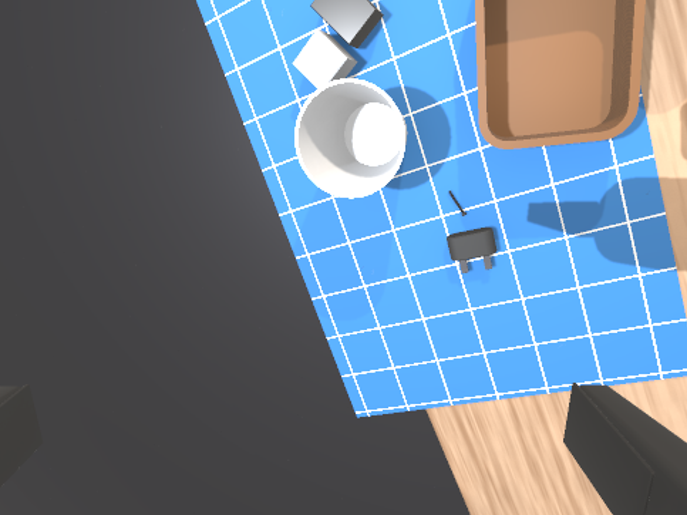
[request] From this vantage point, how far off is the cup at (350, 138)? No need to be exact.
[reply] About 43 cm from the camera.
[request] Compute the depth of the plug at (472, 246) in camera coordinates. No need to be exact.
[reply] 42 cm, roughly.
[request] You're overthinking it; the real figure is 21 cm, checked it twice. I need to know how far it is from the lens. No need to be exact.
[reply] 21 cm.
